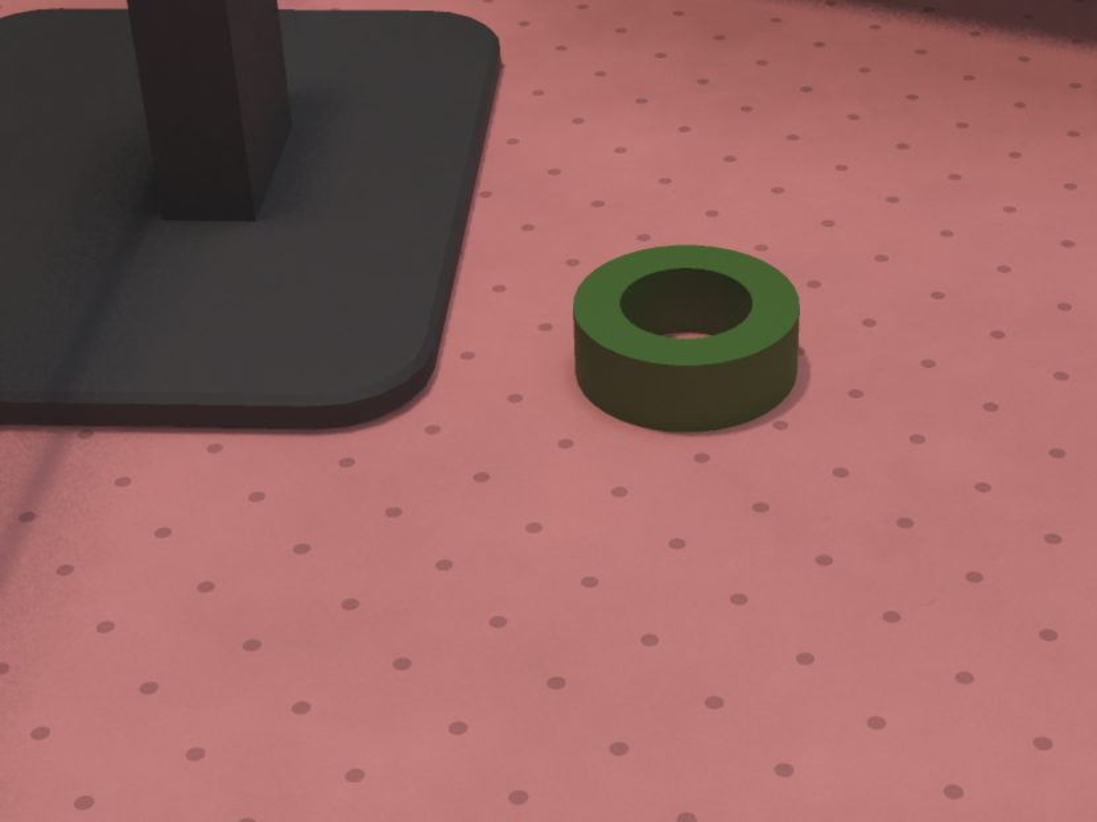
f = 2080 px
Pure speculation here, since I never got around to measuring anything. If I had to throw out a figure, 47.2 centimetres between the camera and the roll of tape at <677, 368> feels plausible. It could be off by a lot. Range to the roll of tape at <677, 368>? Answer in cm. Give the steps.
Physical span ≈ 5.3 cm
Edge pixels: (574, 339), (797, 339)
Span in pixels = 797 − 574 = 223 px
Distance from the camera = focal length × physical span / span in pixels = 2080 × 5.3 / 223 = 49.4 cm
